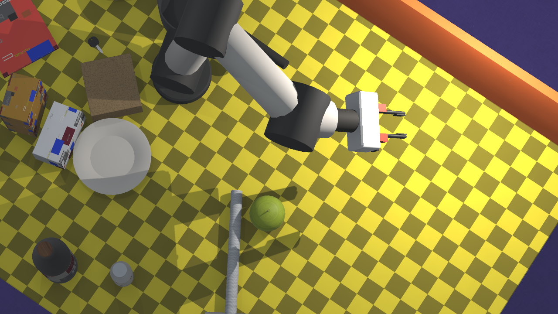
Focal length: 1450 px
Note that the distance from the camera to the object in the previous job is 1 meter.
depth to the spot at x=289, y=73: 3.25 meters
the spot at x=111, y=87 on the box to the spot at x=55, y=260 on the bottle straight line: 0.44 meters
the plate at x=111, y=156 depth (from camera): 3.19 meters
